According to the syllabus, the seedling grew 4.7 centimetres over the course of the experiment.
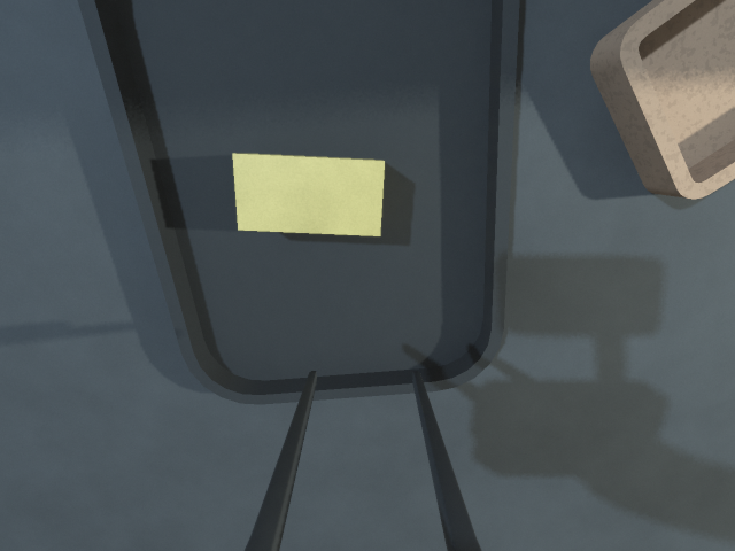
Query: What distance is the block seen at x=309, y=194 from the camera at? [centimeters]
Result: 14 centimetres
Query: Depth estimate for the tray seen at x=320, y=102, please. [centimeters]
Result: 15.5 centimetres
